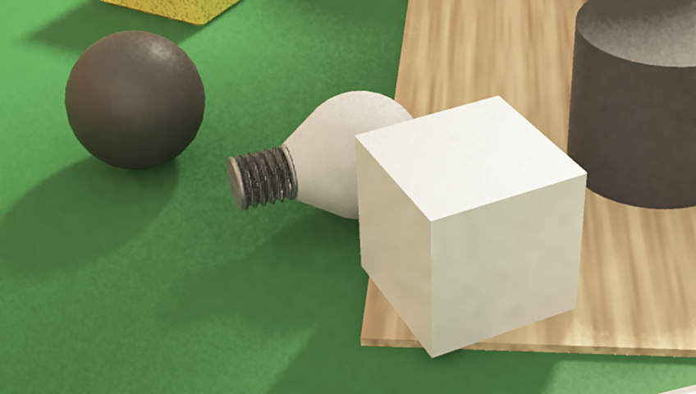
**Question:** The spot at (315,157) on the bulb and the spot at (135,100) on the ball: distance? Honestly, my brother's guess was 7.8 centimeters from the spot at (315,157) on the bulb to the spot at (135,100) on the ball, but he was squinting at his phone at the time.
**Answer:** 6.4 centimeters.

